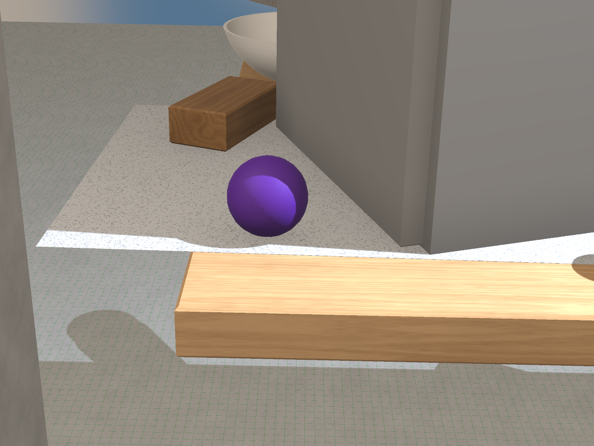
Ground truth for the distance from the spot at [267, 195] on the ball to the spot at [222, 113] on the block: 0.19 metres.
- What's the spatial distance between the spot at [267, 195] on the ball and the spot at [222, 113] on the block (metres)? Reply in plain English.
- That's given as 0.19 metres.
